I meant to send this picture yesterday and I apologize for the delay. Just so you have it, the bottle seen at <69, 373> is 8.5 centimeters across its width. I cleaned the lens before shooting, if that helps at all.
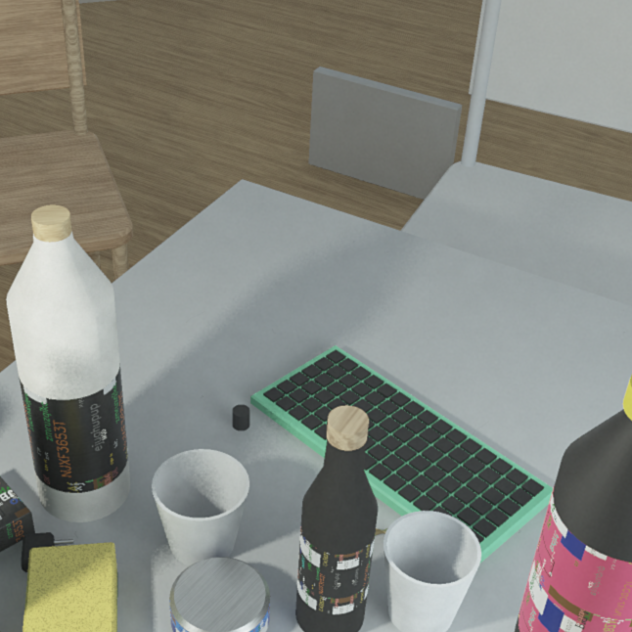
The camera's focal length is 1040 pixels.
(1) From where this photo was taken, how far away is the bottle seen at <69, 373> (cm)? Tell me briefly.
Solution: The camera is separated from the bottle seen at <69, 373> by 86.3 centimeters.
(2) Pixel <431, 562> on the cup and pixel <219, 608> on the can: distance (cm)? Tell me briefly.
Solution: From pixel <431, 562> on the cup to pixel <219, 608> on the can it is 19.1 centimeters.
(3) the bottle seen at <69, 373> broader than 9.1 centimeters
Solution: no
